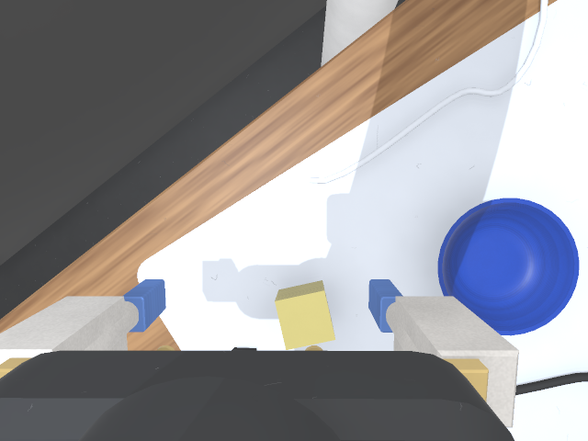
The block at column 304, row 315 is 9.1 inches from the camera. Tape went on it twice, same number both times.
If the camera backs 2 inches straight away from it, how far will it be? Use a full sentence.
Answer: Going by the figure you gave, it's 11.1 inches.
